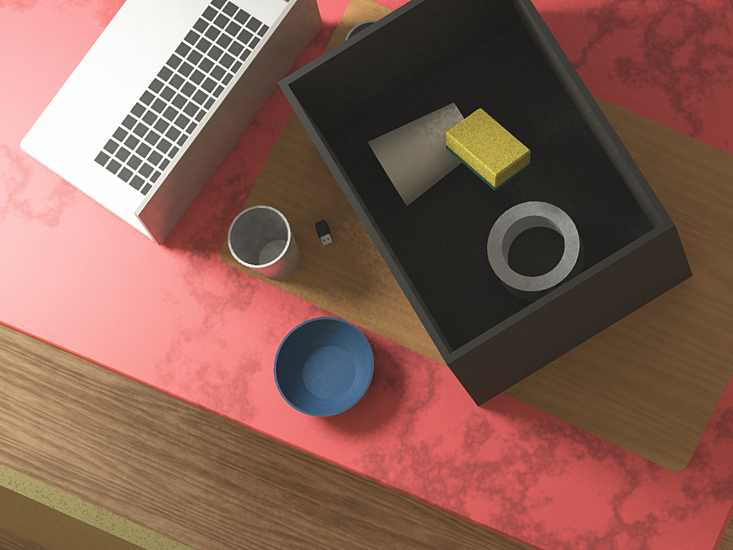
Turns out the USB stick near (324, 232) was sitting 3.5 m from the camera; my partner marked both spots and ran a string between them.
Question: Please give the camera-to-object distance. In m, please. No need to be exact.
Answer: 3.5 m.

